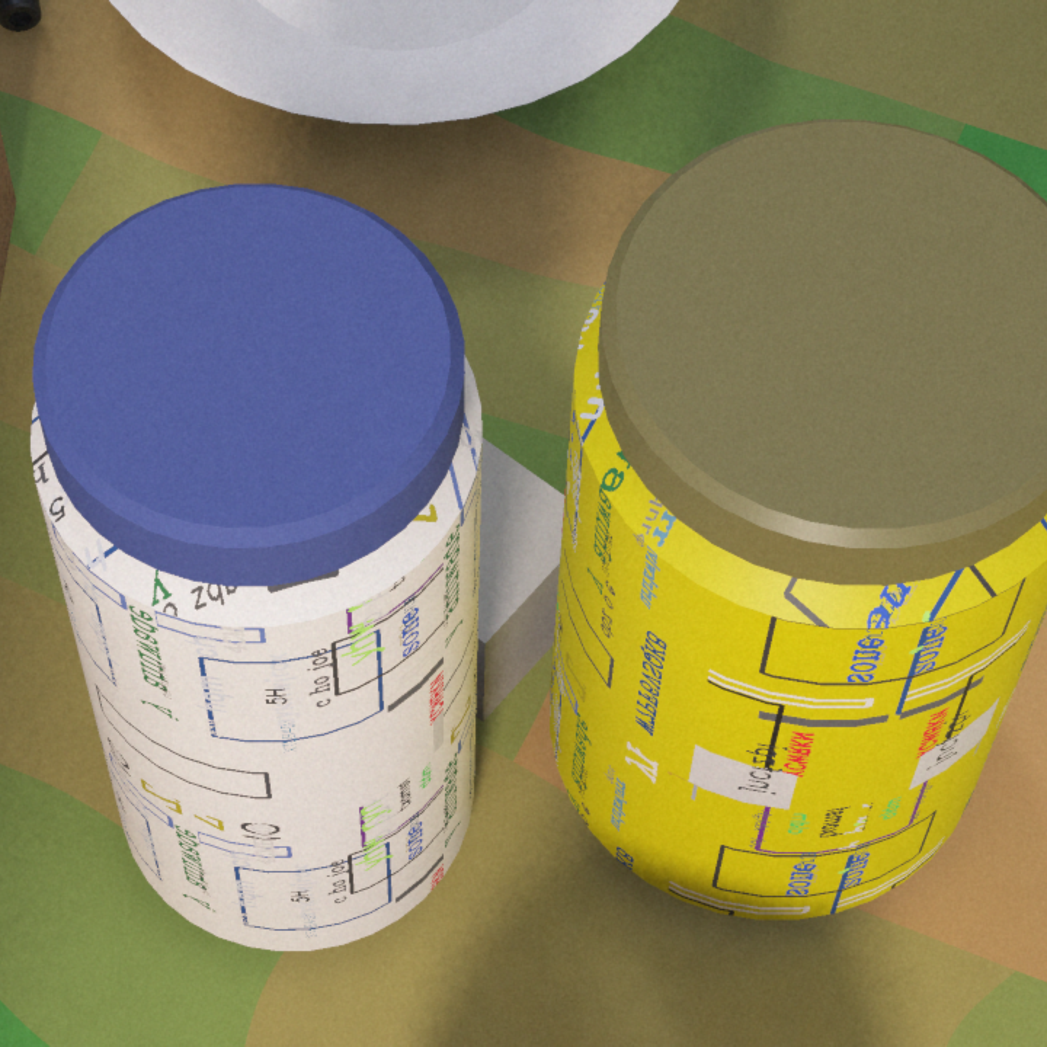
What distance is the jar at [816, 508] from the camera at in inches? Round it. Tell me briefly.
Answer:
Roughly 15 inches from the viewpoint.
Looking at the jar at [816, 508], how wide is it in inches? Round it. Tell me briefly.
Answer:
3 inches, roughly.
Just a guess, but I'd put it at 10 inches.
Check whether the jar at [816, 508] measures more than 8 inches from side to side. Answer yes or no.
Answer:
No
